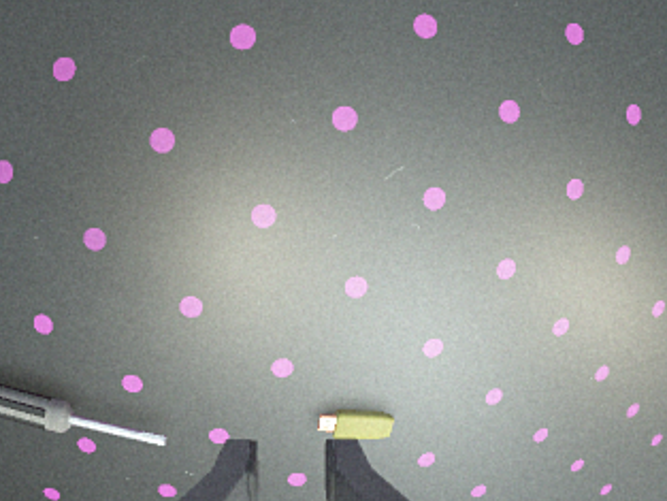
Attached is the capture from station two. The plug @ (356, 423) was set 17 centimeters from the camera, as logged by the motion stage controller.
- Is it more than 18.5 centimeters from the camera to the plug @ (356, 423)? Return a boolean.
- false
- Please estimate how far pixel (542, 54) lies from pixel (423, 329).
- 9.9 centimeters
